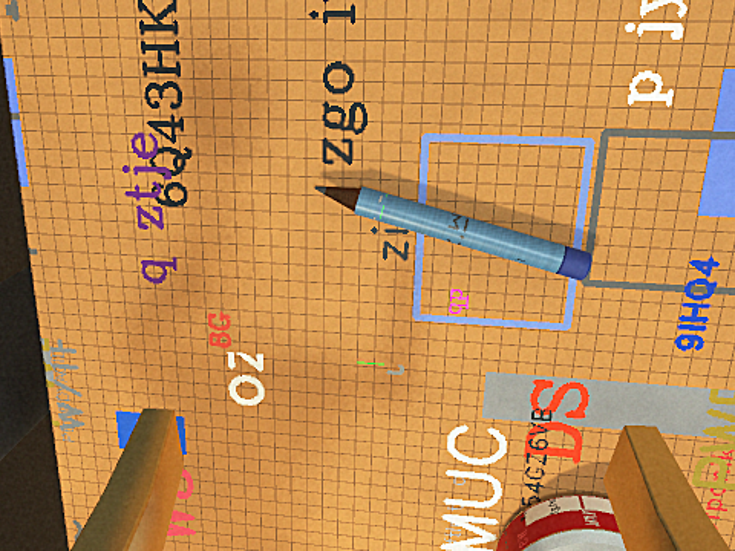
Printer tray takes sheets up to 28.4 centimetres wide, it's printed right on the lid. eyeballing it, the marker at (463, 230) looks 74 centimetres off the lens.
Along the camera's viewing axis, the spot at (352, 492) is 38.3 centimetres out.
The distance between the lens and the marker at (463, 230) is 31.7 centimetres.
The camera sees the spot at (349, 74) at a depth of 31.3 centimetres.
